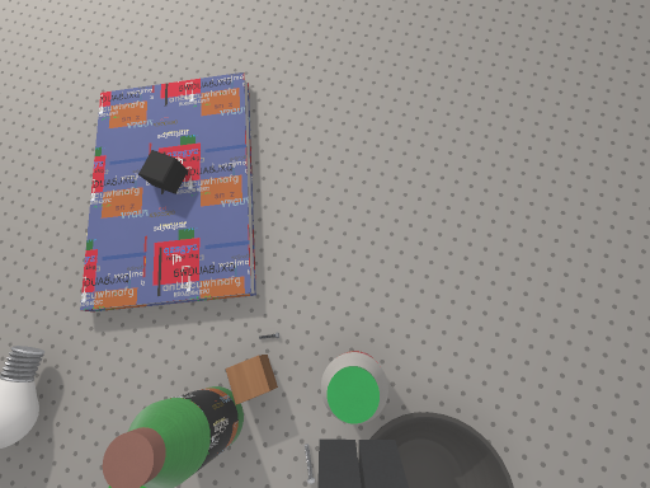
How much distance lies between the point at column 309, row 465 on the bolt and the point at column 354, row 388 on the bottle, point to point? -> 14.2 cm
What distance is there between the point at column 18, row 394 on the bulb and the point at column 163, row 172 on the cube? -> 22.6 cm
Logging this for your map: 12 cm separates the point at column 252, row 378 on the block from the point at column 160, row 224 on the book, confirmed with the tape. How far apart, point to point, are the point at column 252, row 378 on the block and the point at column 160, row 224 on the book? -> 12 cm
